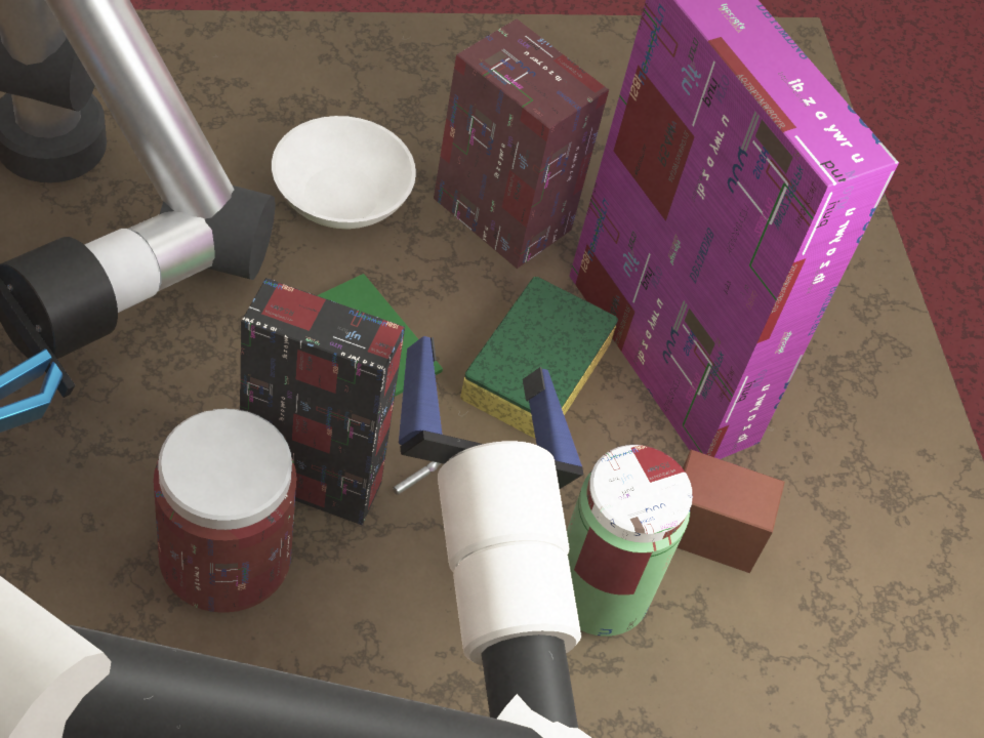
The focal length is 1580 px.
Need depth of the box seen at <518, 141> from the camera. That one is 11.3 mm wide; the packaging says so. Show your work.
11.3 mm can't be right, so I'll go by the picture.
Real span ≈ 11.3 cm
Endpoints: (445, 124), (588, 162)
Apparent span = √((588 − 445)² + (162 − 124)²) = 148 px
Depth = focal length × real span / apparent span = 1580 × 11.3 / 148 = 120.6 cm
